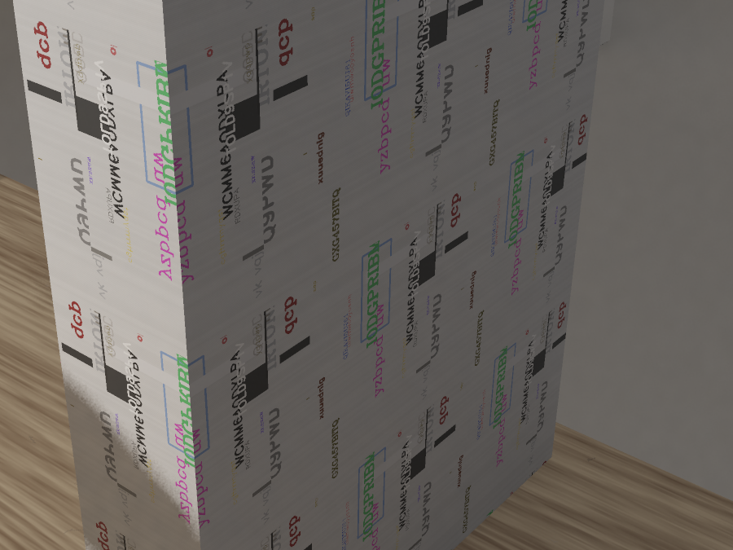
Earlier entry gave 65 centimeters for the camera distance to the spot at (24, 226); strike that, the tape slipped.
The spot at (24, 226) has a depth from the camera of 71.6 centimeters.
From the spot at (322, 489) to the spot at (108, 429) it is 7.5 centimeters.
